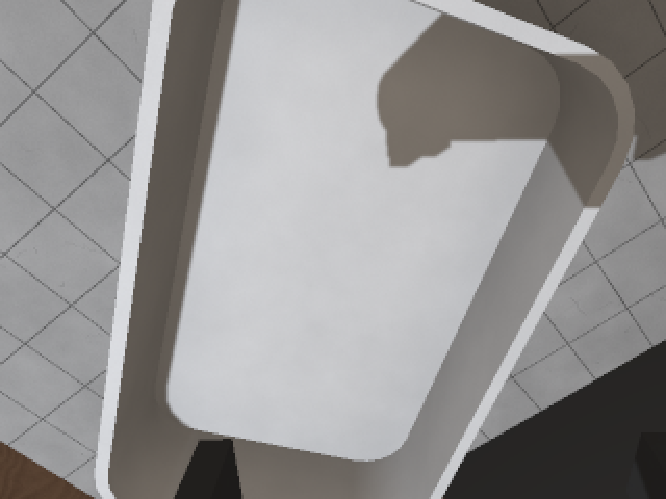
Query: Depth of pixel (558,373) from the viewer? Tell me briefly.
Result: The camera is 29.4 cm from pixel (558,373).
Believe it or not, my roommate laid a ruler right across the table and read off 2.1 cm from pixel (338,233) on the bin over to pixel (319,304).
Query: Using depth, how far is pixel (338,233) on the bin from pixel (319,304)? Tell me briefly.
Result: That's given as 2.1 cm.
